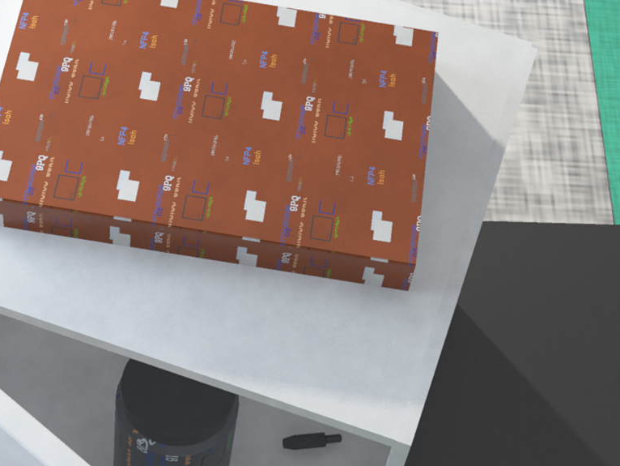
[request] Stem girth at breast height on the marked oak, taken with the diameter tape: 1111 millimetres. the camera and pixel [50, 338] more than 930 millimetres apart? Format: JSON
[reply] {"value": true}
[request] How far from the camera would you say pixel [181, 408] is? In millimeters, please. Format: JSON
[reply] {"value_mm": 937}
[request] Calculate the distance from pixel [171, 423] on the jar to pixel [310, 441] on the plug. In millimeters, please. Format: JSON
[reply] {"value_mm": 178}
